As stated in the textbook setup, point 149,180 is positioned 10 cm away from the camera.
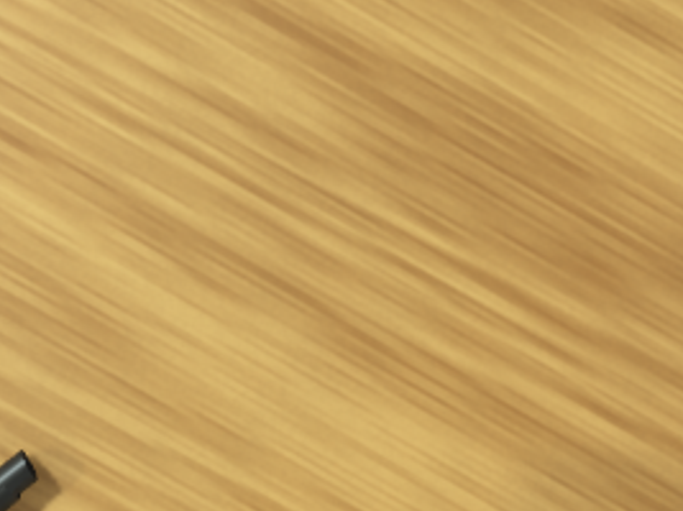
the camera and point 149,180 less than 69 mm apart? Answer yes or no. No
